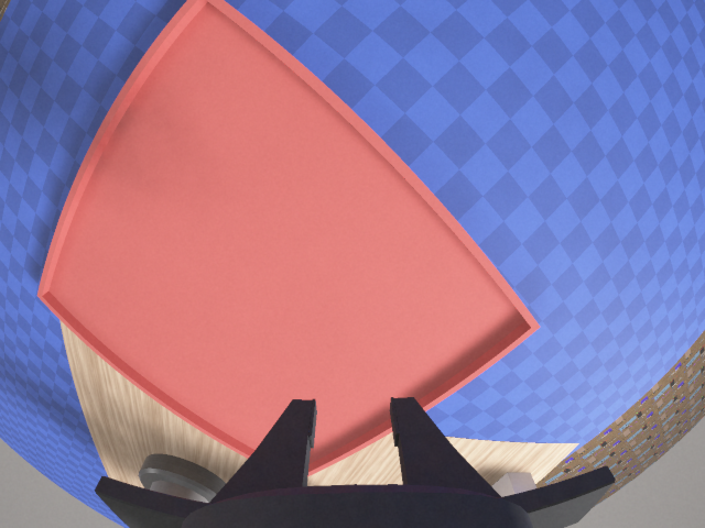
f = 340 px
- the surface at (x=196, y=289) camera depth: 15.9cm.
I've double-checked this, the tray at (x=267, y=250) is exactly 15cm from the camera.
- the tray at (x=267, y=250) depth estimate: 15cm.
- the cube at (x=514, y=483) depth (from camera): 23.2cm.
